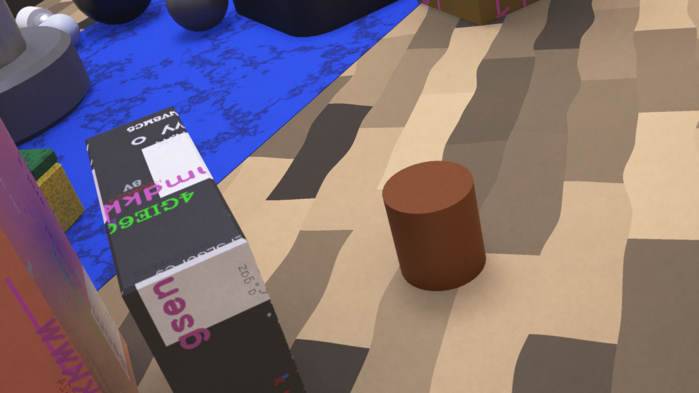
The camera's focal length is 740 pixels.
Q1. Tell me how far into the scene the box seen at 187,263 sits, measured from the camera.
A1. 14 centimeters.

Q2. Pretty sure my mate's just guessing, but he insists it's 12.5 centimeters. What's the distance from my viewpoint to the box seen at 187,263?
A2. 14 centimeters.

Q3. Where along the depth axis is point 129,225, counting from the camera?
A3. 15.6 centimeters.

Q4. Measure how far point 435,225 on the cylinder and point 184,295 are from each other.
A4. 9 centimeters.

